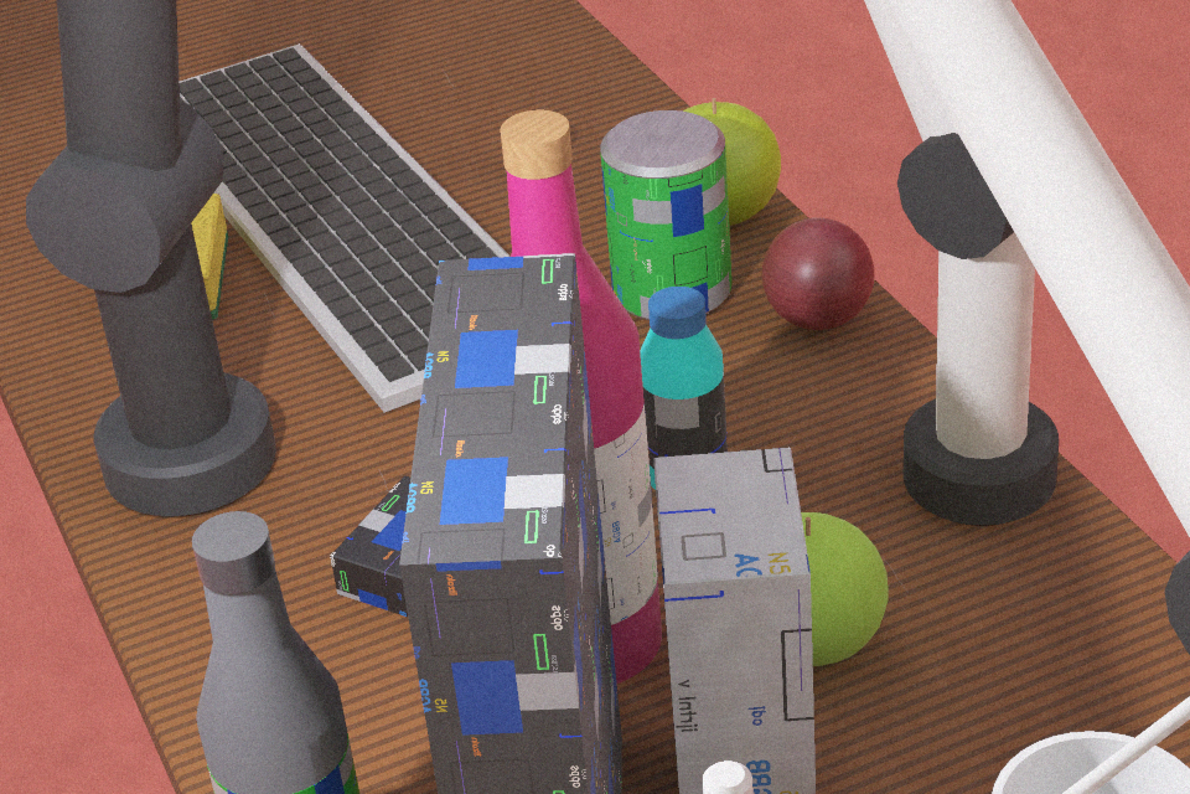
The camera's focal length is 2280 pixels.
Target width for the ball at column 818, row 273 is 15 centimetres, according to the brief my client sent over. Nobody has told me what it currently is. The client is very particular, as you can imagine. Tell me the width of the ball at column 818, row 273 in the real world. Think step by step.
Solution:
Depth ≈ 133.6 cm
Endpoints: (762, 273), (873, 273)
Span in pixels = 873 − 762 = 111 px
Physical span = depth × span in pixels / focal length = 133.6 × 111 / 2280 = 6.5 cm
